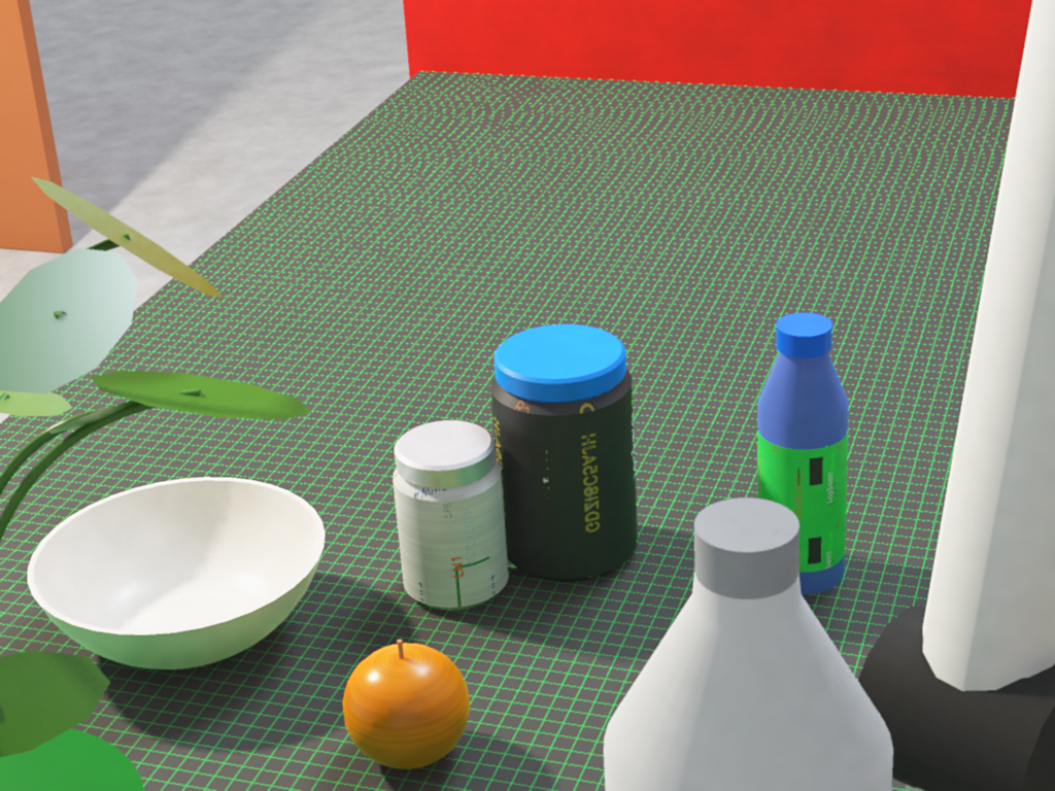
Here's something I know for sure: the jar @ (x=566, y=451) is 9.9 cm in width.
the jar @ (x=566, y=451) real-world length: 18.6 cm.
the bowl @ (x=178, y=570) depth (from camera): 138.9 cm.
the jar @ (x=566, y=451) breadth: 9.9 cm.
